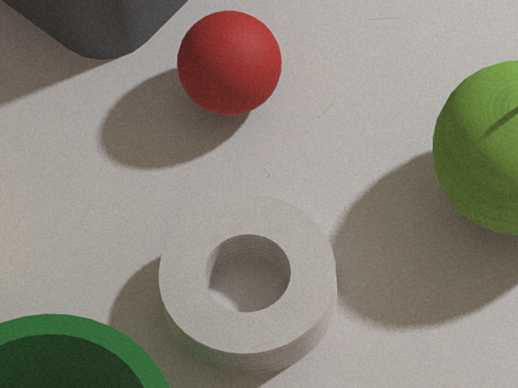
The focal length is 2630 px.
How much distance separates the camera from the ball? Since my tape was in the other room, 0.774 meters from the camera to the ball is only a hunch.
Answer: about 0.979 meters
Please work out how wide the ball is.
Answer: about 0.039 meters
